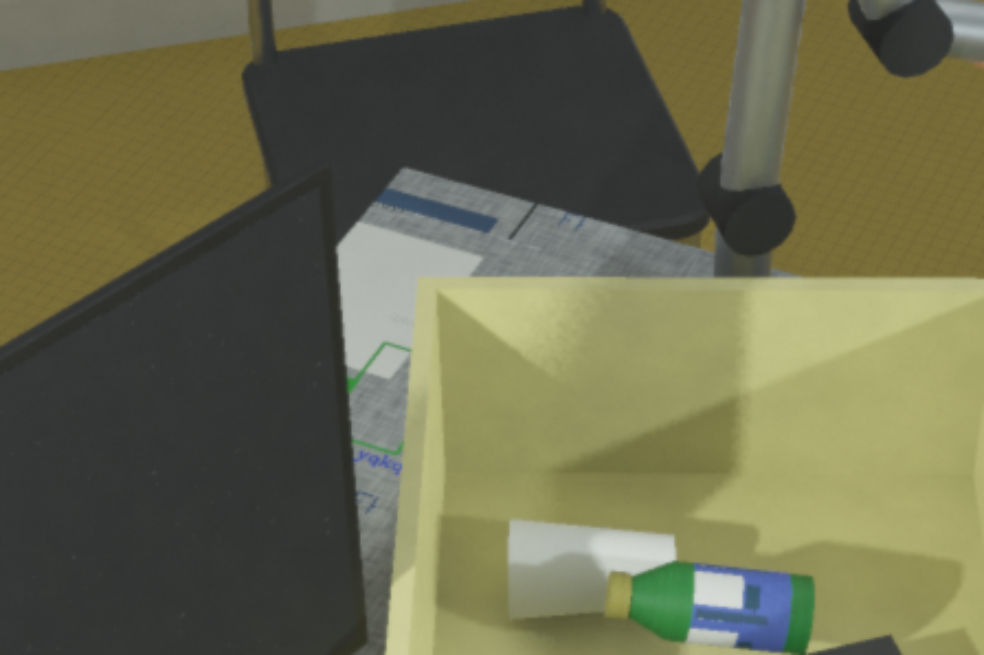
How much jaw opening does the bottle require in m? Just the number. 0.05
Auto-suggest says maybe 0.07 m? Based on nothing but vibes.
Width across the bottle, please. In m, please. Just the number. 0.05
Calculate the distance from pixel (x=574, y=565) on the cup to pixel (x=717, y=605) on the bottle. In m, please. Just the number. 0.12
